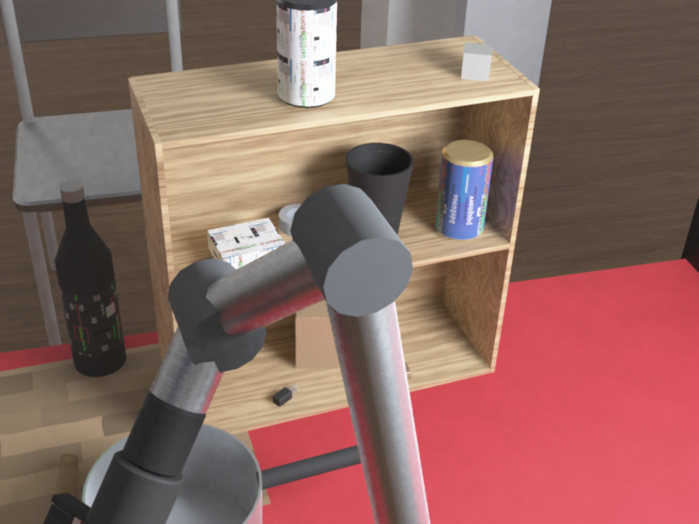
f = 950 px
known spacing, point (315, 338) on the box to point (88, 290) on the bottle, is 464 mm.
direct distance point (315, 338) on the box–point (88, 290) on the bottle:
464 mm.
